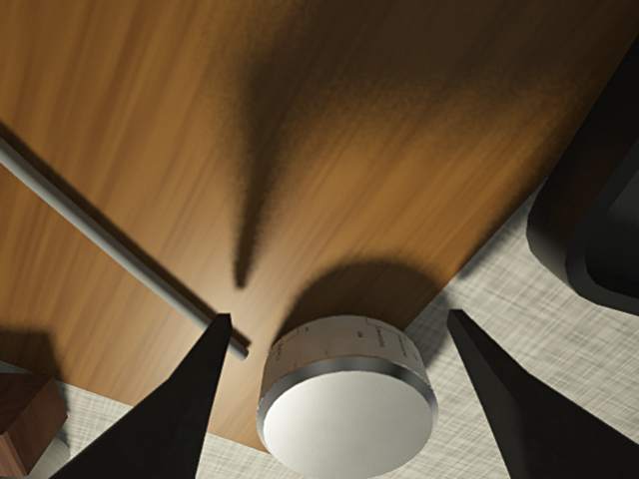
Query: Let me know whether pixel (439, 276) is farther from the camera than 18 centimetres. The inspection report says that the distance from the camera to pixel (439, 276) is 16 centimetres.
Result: no
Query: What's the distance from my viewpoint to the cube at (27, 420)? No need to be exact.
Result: roughly 16 centimetres
